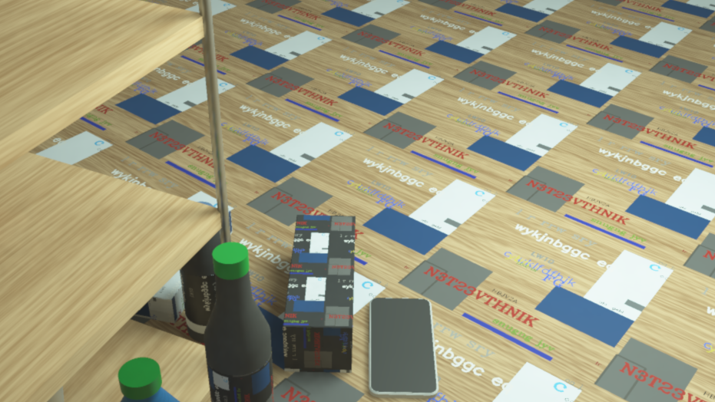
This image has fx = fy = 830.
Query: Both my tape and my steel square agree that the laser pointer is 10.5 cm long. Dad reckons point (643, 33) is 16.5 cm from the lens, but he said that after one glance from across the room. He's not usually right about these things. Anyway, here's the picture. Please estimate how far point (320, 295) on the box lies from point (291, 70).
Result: 69.9 cm
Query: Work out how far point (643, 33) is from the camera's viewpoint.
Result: 169 cm
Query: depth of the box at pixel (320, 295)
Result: 90.9 cm
